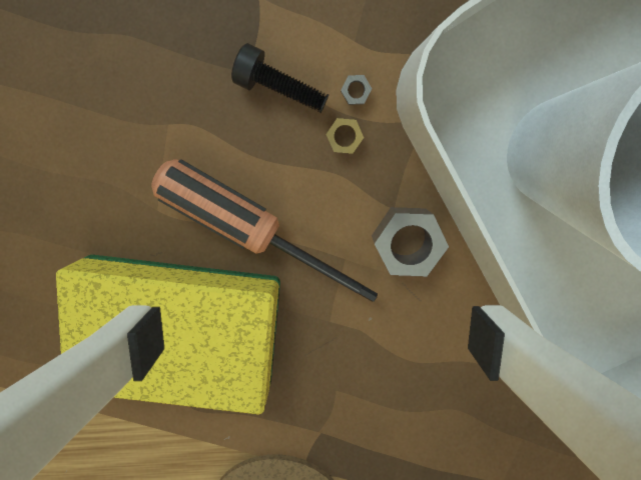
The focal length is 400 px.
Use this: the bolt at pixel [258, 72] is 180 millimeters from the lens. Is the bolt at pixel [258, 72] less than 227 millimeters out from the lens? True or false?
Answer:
True.
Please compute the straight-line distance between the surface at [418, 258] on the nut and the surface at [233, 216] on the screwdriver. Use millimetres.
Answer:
94 millimeters.
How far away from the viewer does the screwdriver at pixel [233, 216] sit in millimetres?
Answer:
189 millimeters.
